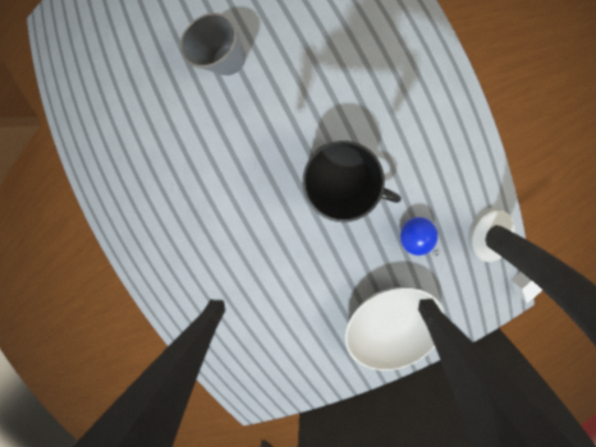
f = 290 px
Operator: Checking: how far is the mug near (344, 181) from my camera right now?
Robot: about 405 mm
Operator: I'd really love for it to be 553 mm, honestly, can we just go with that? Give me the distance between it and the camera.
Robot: about 405 mm
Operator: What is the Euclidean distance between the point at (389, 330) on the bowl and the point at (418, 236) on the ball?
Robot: about 196 mm
